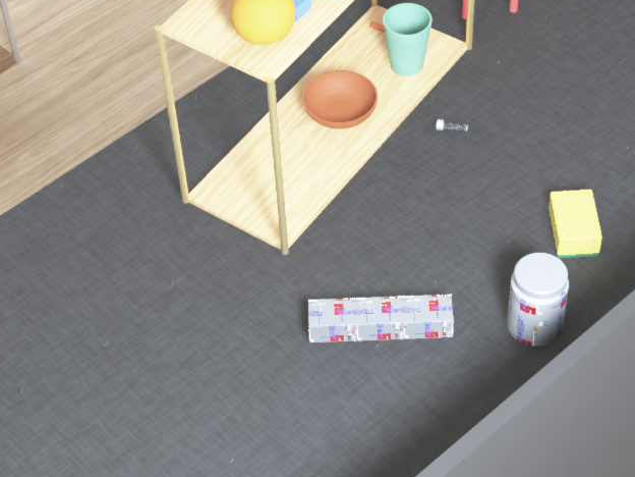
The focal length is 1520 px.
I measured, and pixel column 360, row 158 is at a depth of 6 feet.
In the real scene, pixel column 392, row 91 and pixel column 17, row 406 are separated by 2 feet, point to point.
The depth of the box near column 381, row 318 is 5 feet.
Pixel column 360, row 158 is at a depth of 6 feet.
